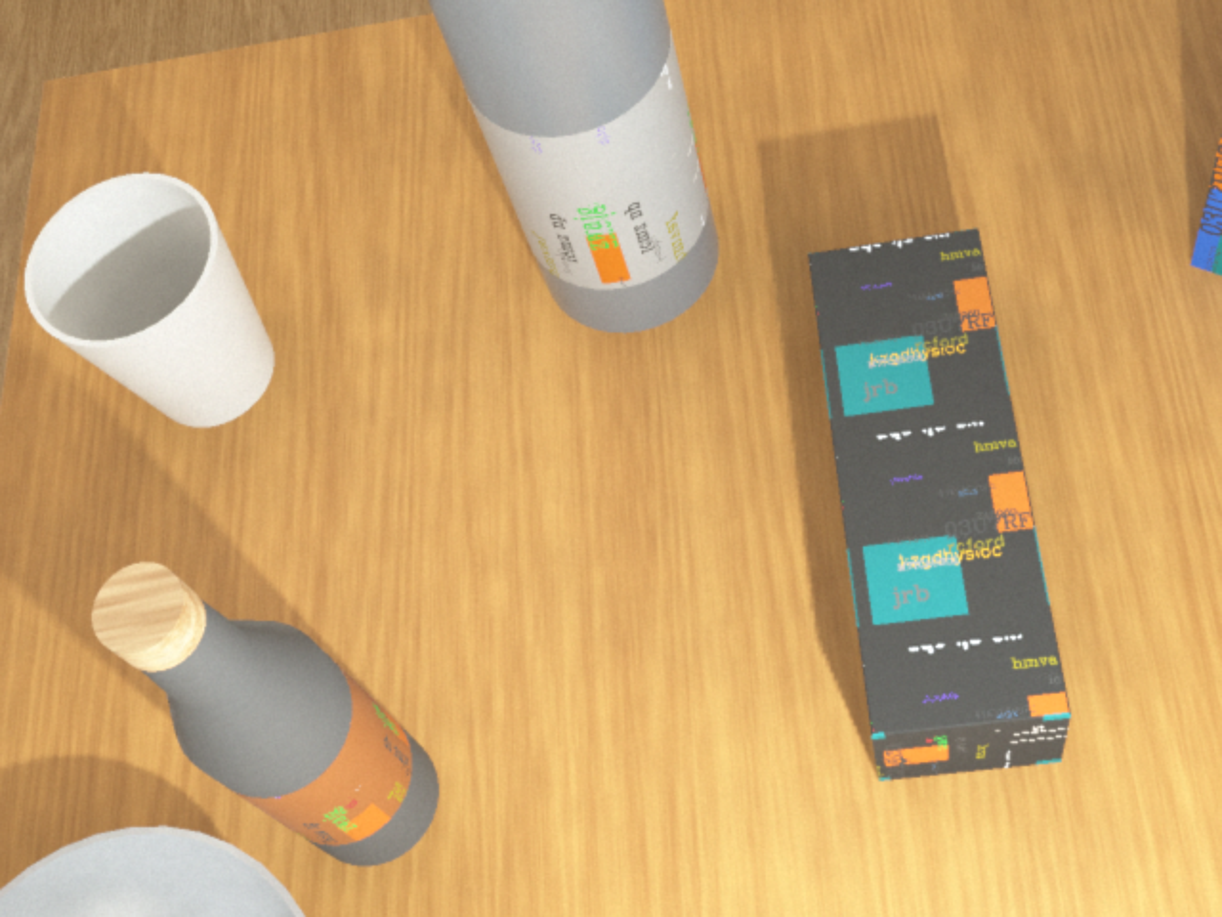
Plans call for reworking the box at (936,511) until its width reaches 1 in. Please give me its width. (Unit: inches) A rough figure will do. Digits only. 3
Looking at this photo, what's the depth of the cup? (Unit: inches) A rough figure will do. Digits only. 31
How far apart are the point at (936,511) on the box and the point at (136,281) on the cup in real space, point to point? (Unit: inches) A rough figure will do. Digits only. 16
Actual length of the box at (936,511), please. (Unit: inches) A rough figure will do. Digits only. 9
